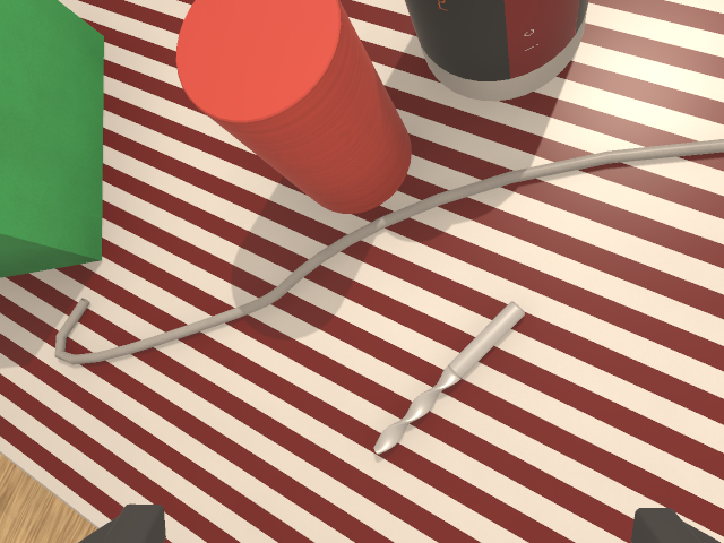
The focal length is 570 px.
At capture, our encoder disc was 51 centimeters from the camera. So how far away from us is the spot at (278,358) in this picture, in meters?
~0.219 metres.
